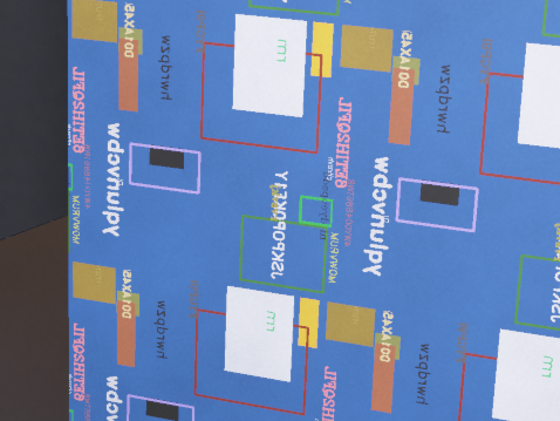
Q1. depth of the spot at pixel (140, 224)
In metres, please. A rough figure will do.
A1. Along the camera's viewing axis, the spot at pixel (140, 224) is 0.45 meters out.

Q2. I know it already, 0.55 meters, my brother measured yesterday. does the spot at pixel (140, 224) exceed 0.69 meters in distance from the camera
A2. No

